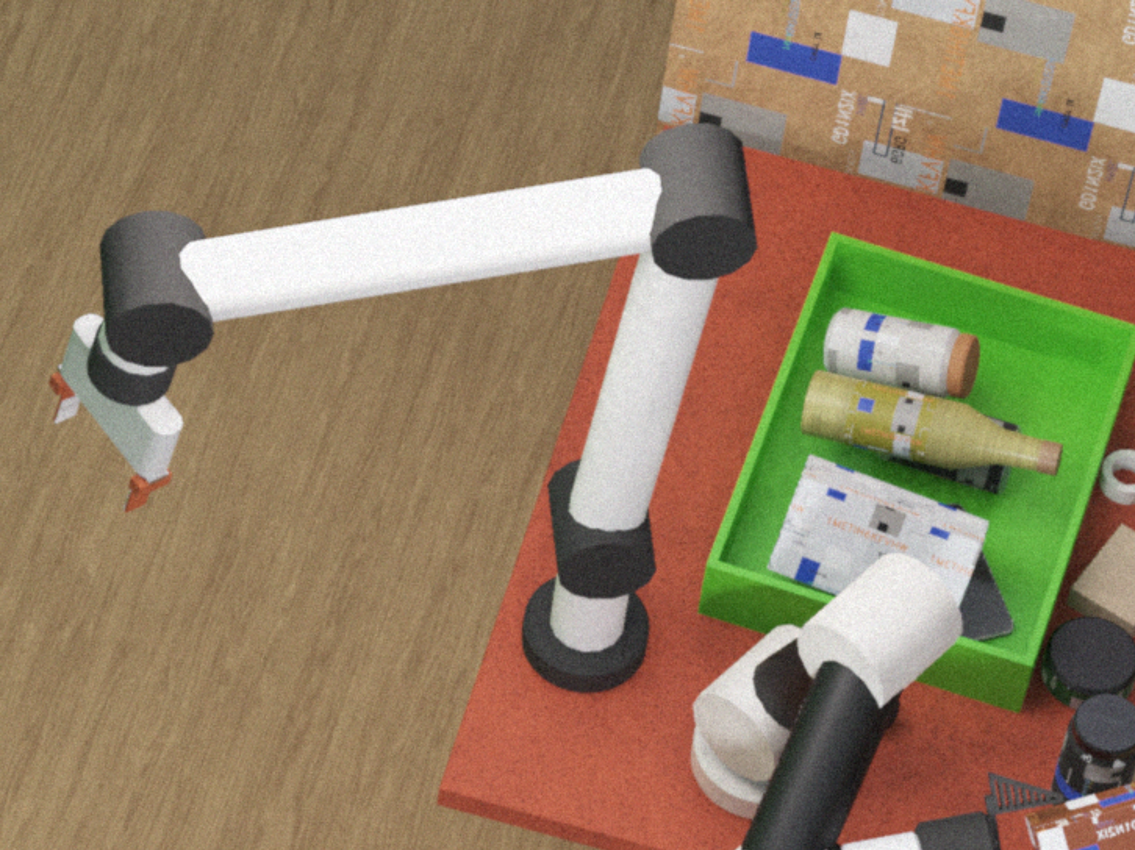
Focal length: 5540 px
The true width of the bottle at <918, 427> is 0.06m.
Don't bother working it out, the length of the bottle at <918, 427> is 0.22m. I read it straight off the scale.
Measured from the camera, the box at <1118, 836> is 4.25m away.
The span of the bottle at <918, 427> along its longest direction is 0.22m.
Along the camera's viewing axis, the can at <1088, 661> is 4.6m out.
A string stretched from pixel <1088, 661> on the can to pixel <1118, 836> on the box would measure 0.37m.
